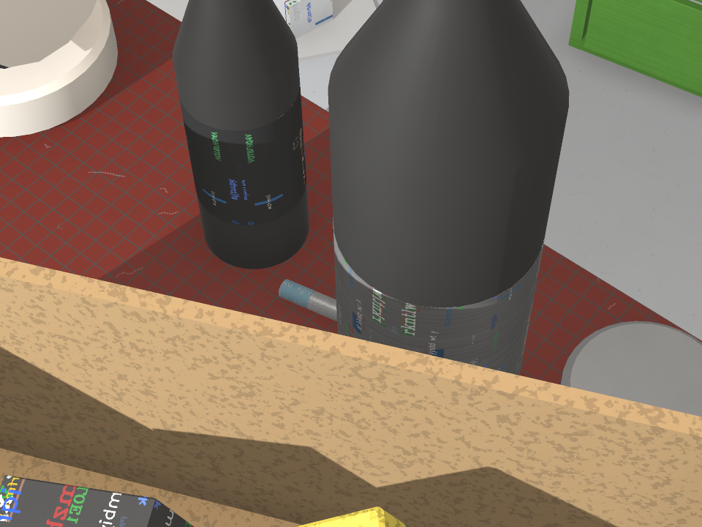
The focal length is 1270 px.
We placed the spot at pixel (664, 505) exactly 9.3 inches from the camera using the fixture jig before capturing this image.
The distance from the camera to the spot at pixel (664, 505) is 9.3 inches.
